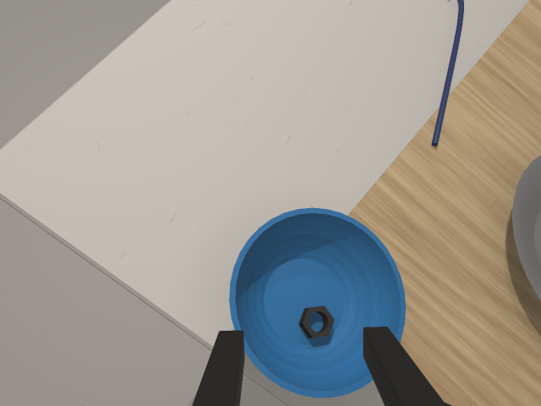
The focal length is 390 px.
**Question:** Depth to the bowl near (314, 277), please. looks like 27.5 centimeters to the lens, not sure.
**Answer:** 23.1 centimeters

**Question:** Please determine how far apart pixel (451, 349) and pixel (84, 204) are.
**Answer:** 23.3 centimeters

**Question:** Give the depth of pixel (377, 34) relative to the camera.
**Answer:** 30.9 centimeters

